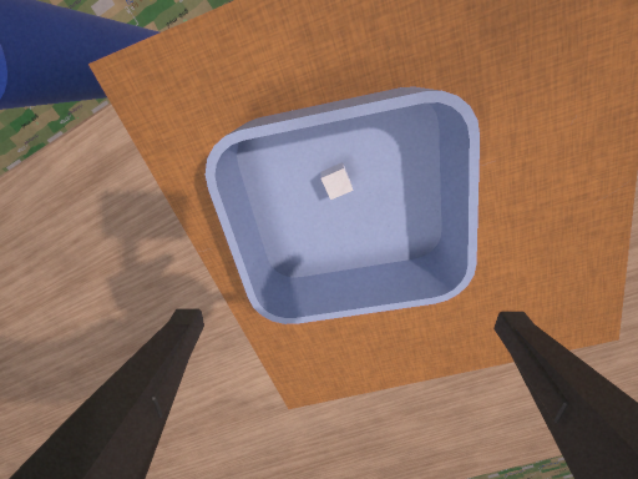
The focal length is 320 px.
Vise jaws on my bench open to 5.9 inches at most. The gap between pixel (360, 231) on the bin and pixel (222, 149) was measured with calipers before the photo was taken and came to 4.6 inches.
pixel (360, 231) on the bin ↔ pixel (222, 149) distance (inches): 4.6
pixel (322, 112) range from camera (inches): 6.2
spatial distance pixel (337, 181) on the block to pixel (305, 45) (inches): 3.2
